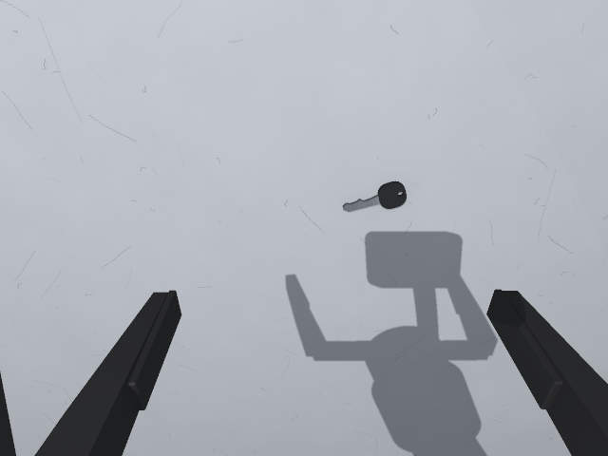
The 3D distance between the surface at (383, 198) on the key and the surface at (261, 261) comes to 10.2 cm.
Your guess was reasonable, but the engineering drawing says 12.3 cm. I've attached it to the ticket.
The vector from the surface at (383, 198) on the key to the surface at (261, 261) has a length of 12.3 cm.
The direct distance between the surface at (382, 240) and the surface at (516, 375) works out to 25.3 cm.
